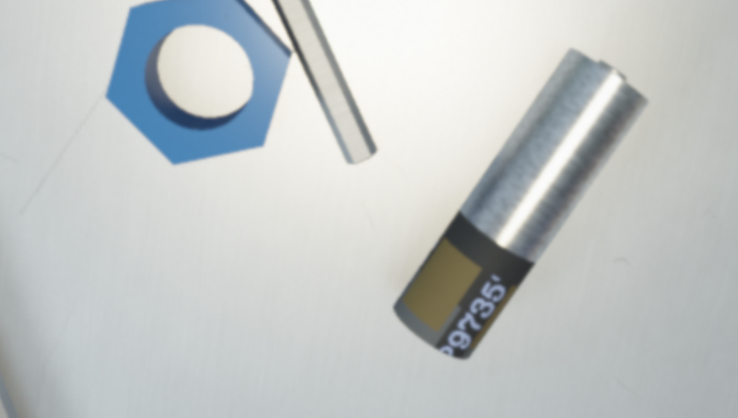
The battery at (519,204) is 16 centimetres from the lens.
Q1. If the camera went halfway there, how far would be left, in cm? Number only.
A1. 8

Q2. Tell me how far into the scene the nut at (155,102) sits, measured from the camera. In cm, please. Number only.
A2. 15.9

